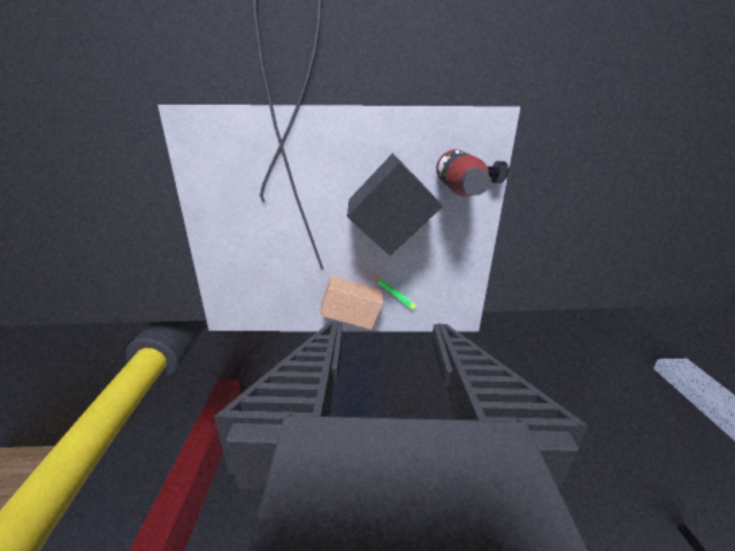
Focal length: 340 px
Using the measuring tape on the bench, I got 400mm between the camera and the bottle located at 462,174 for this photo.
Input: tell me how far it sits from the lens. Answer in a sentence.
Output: The stated value is 400mm.
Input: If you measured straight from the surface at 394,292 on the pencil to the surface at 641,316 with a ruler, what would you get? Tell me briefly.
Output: Straight line: 1741mm.
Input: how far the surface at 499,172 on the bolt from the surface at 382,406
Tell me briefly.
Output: 1726mm
